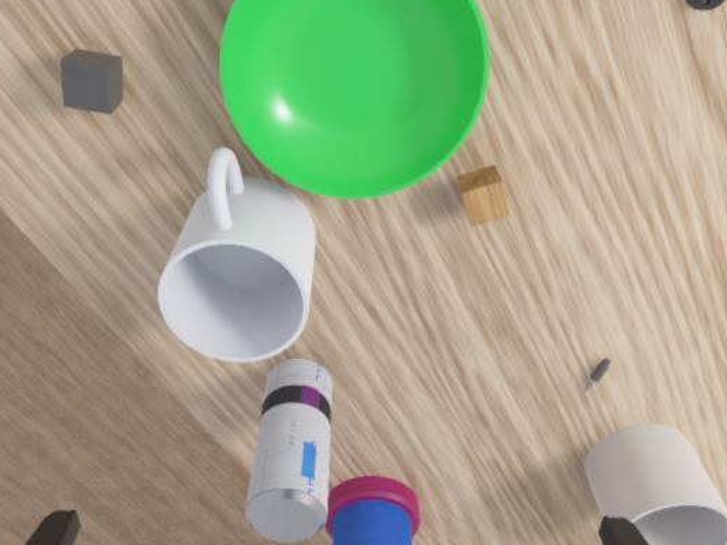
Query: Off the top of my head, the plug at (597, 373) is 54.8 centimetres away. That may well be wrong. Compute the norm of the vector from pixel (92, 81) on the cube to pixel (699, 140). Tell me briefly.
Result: Approximately 37 centimetres.
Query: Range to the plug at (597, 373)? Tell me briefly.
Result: I'd estimate 51.5 centimetres.
